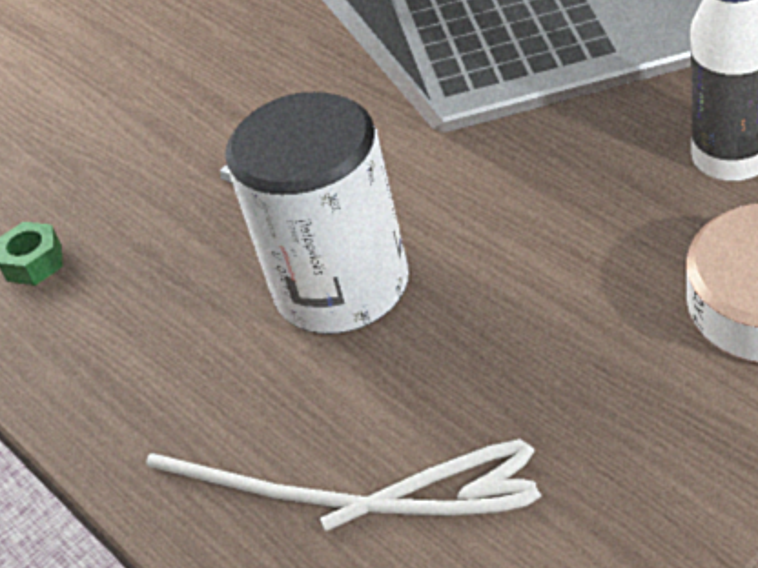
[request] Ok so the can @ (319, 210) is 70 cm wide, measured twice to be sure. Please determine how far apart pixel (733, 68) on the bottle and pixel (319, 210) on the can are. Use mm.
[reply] approximately 228 millimeters
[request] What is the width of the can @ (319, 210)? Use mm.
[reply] 70 cm can't be right. It looks like about 70 millimeters.
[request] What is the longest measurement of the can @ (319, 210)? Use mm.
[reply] approximately 125 millimeters
